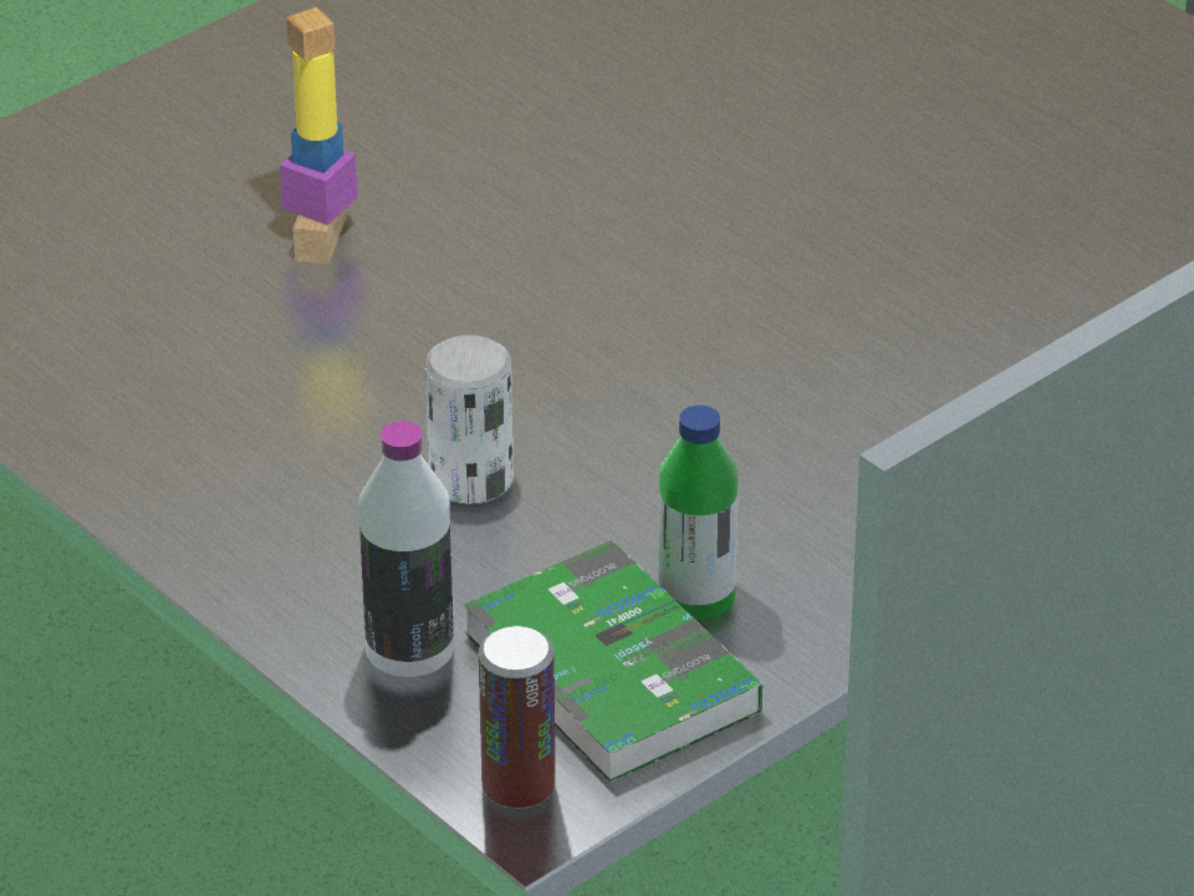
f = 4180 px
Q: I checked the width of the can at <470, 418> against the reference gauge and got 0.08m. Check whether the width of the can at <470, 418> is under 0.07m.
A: No.
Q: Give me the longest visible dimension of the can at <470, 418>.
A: 0.16m.
